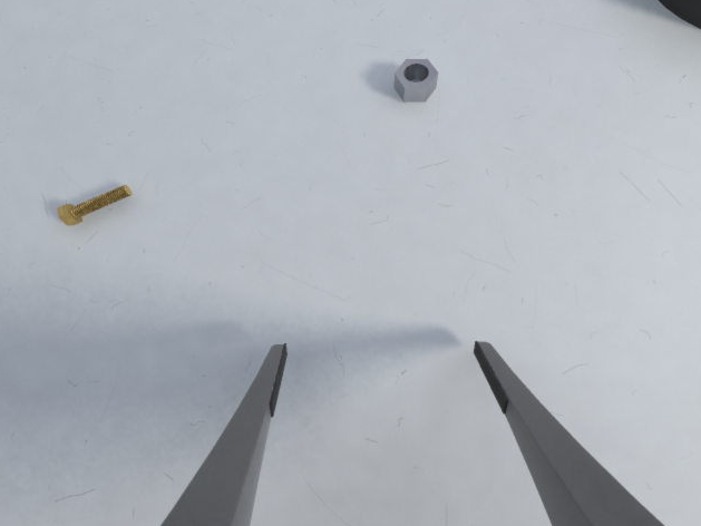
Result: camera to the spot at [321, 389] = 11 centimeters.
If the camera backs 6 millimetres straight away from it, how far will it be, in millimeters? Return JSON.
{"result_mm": 116}
